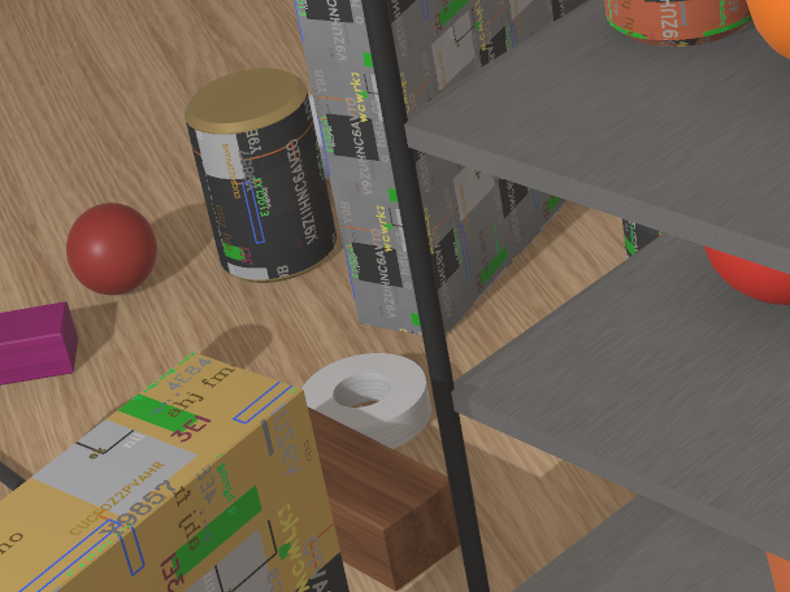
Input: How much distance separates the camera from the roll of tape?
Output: The camera sees the roll of tape at a depth of 1171 mm.
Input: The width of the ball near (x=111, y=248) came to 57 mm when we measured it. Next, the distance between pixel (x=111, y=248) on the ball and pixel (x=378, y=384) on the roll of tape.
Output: In the real scene, pixel (x=111, y=248) on the ball and pixel (x=378, y=384) on the roll of tape are separated by 223 mm, point to point.
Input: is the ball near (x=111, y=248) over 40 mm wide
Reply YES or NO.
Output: YES
